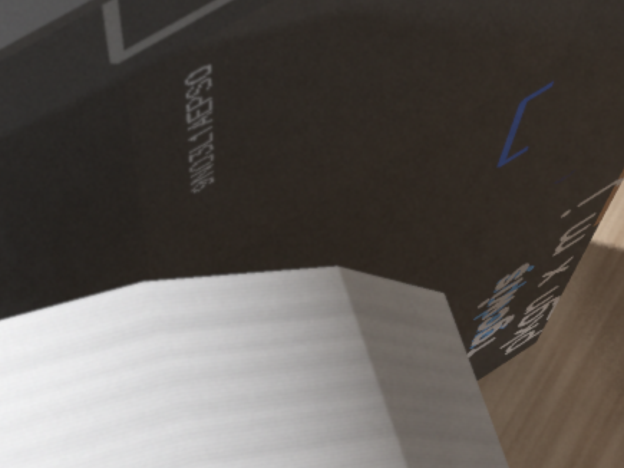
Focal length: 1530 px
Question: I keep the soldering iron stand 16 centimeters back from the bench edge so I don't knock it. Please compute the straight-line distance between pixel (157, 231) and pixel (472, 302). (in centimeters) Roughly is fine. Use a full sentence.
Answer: The straight-line distance between pixel (157, 231) and pixel (472, 302) is 17 centimeters.

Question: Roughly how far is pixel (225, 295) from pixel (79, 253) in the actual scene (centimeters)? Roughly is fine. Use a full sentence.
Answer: In the real scene, pixel (225, 295) and pixel (79, 253) are separated by 6 centimeters, point to point.

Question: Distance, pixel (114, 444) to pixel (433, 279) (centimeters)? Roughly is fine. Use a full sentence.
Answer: The direct distance between pixel (114, 444) and pixel (433, 279) works out to 20 centimeters.

